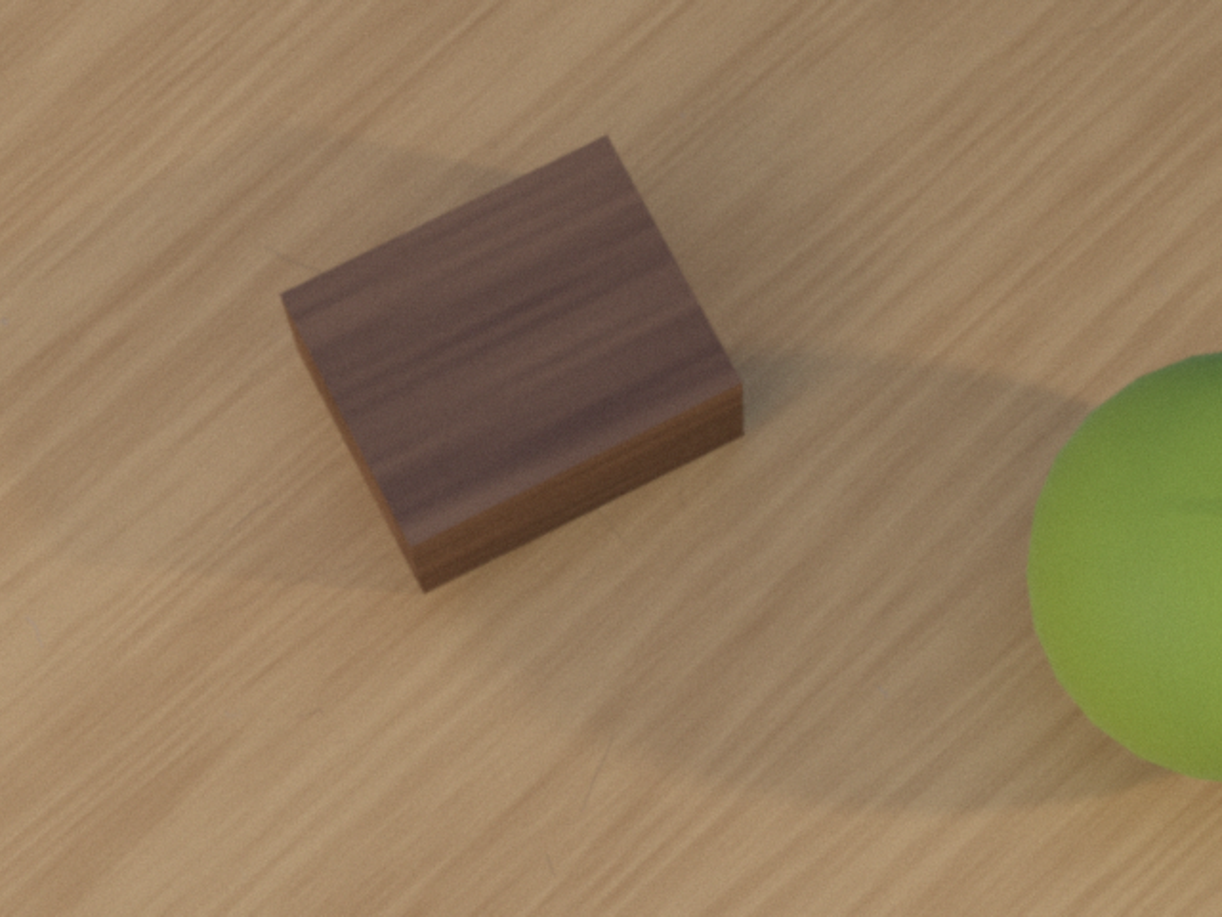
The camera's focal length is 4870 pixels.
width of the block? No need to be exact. 6 cm
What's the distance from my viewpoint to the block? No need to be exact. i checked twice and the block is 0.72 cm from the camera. 0.72 cm can't be right. It looks like about 77 cm.
